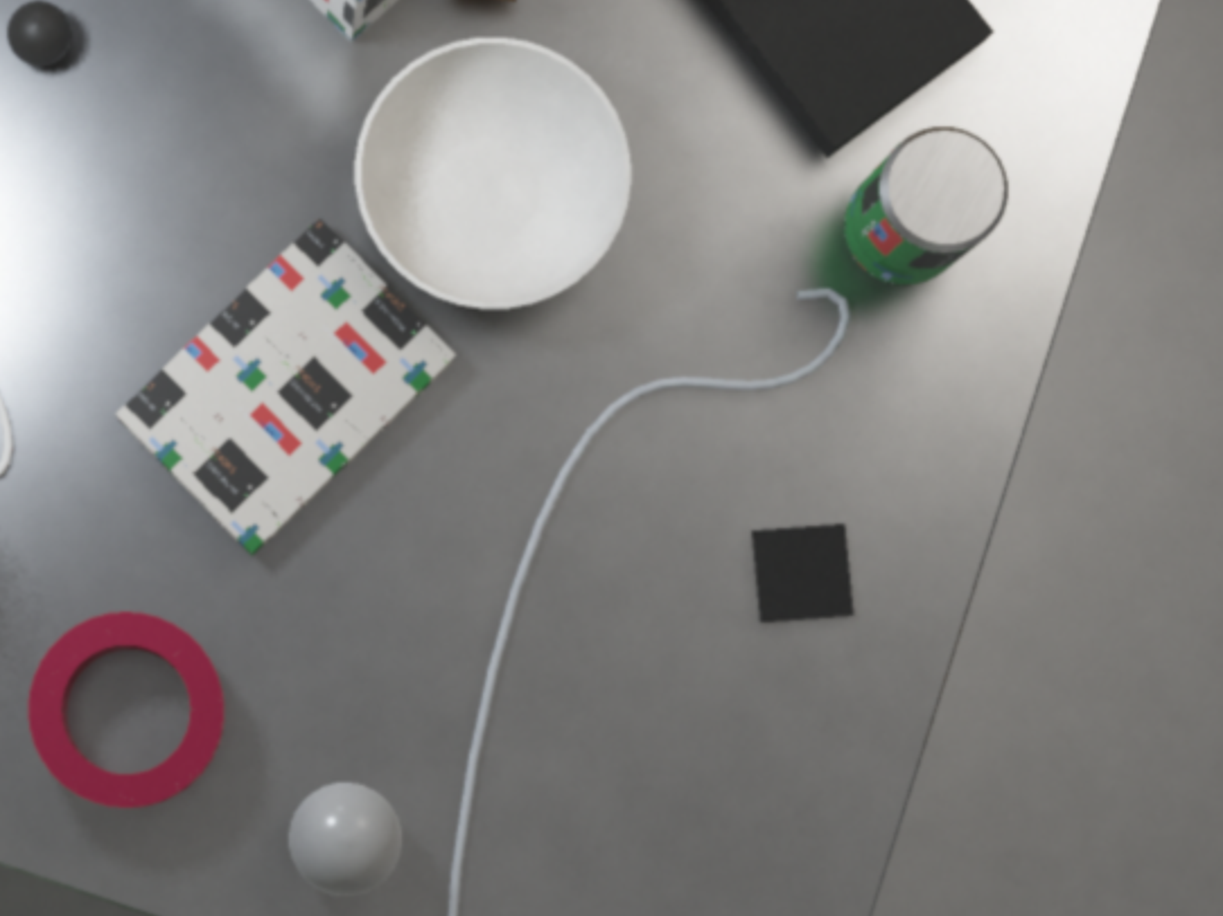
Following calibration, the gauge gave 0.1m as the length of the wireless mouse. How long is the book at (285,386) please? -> 0.17m
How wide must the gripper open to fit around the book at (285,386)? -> 0.12m
